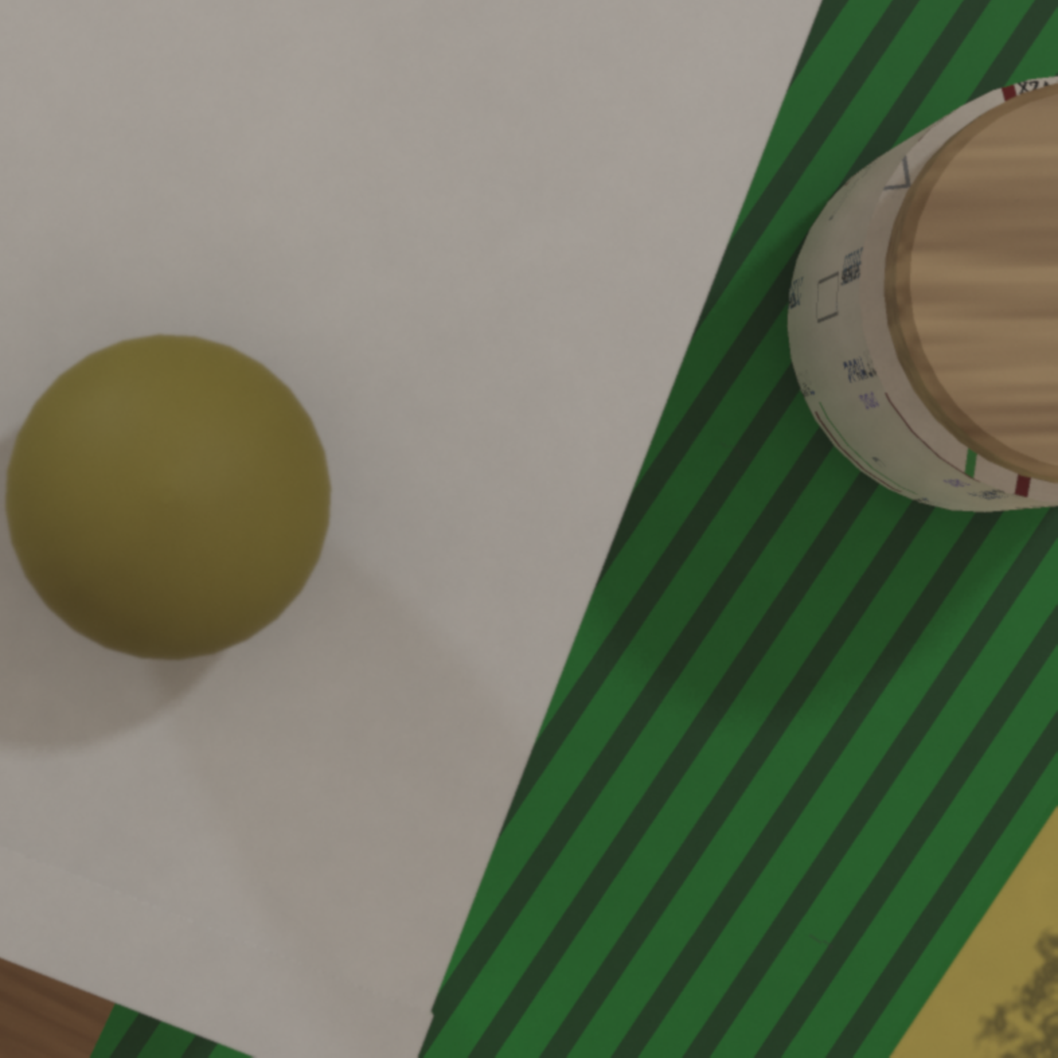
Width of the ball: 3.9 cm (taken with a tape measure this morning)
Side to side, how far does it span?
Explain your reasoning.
True size ≈ 3.9 cm, as given
No estimate is needed, so the answer is 3.9 cm.
